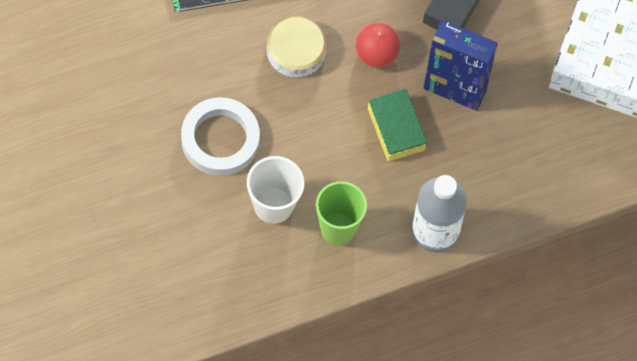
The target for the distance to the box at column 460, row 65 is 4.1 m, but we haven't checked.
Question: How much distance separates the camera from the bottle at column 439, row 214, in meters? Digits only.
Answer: 4.4

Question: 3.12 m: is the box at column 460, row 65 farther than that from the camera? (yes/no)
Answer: Yes

